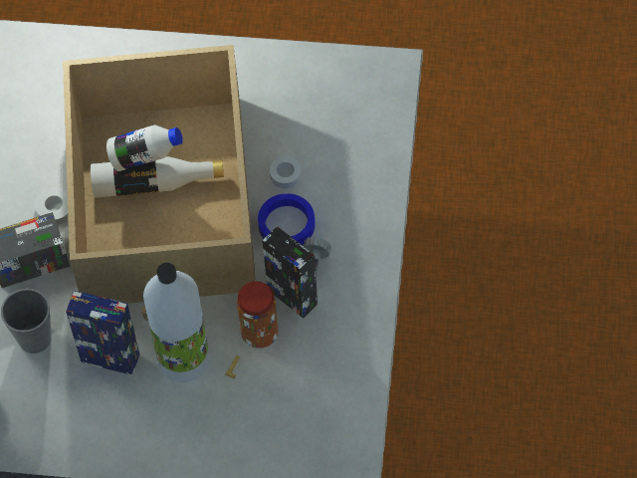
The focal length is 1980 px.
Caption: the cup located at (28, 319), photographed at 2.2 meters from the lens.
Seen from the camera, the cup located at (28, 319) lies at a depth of 2.2 meters.
